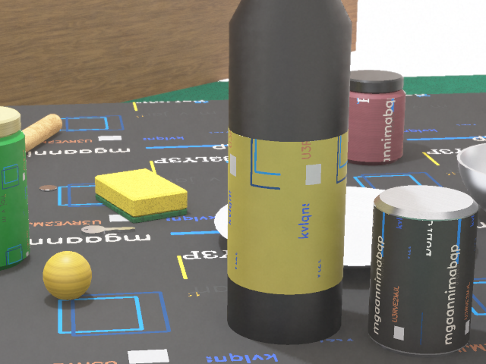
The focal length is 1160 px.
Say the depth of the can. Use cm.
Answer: 81.1 cm
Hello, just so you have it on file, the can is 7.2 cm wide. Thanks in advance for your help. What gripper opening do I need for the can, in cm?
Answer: 7.2 cm
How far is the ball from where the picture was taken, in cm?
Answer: 92.5 cm
